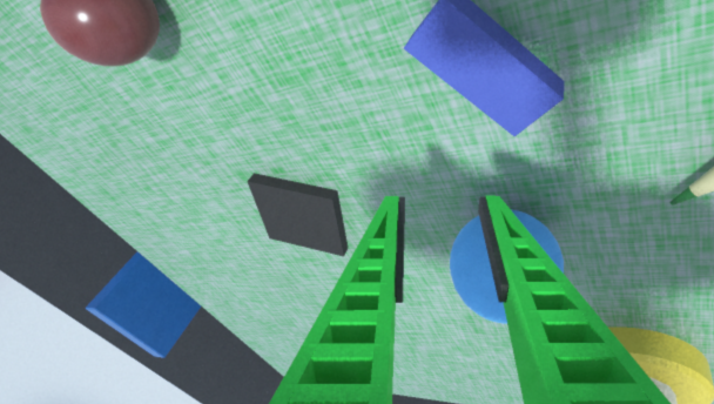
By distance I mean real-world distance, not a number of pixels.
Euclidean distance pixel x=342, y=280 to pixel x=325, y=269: 24 centimeters
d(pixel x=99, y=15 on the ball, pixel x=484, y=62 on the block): 16 centimeters
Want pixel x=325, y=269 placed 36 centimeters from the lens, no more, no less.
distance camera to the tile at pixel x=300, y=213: 28 centimeters
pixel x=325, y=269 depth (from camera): 34 centimeters
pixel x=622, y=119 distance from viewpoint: 16 centimeters
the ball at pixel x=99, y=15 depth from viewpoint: 18 centimeters
